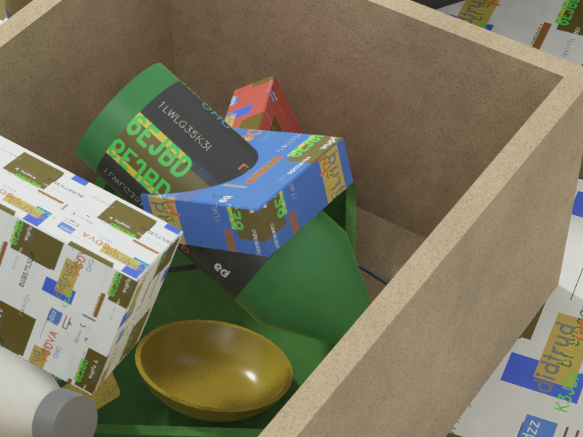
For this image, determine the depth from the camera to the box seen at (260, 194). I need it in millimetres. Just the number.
747
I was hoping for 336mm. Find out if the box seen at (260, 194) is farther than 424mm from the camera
Yep.
